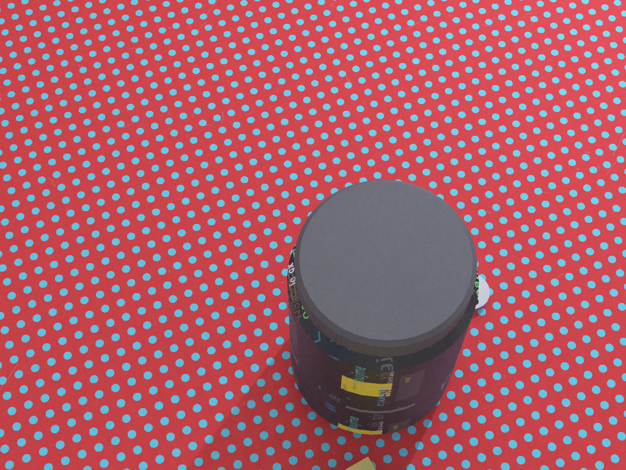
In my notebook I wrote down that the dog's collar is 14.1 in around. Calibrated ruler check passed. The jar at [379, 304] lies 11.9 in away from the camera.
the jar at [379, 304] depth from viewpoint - 11.9 in
